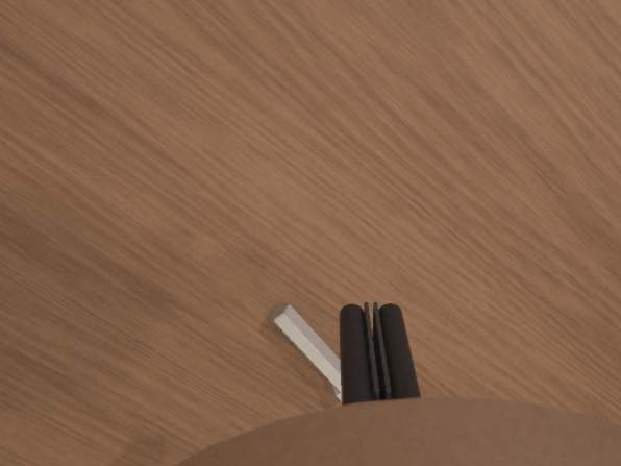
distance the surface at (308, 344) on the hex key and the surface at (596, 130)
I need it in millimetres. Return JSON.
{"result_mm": 129}
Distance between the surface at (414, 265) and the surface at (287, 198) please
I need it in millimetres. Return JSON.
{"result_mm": 55}
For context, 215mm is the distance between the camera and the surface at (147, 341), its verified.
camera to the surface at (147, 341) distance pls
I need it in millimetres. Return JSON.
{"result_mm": 215}
